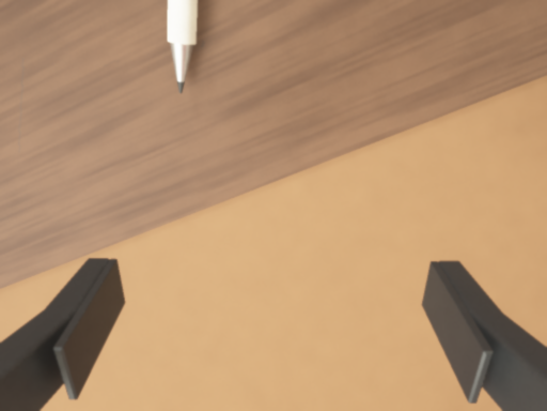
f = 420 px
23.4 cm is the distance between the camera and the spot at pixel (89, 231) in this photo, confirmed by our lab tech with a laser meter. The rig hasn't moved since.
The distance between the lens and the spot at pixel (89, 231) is 23.4 cm.
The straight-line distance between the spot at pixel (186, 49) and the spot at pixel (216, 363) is 20 cm.
